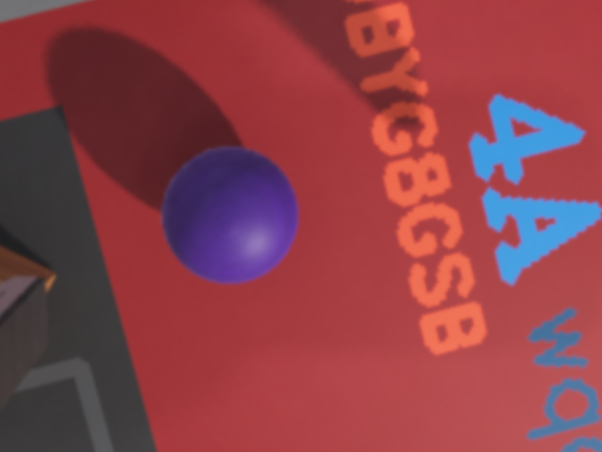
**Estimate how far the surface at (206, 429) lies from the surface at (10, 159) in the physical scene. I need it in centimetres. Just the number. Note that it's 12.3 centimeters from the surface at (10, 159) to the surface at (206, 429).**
12.3

